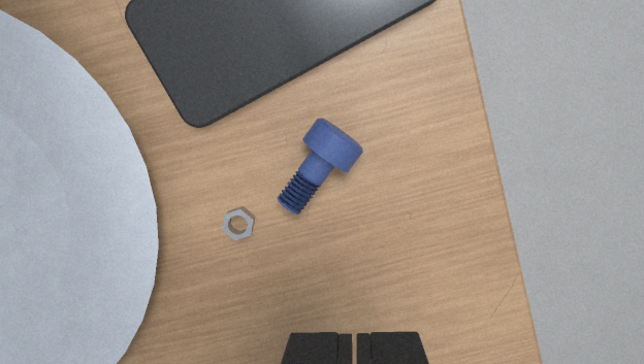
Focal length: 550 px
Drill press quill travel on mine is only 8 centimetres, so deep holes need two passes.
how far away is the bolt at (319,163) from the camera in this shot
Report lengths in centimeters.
28.5 centimeters

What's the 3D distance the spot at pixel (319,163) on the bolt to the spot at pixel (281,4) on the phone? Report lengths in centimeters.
8.6 centimeters

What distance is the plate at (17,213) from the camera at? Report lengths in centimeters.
31.6 centimeters

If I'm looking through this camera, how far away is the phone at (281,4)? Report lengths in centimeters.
28.5 centimeters

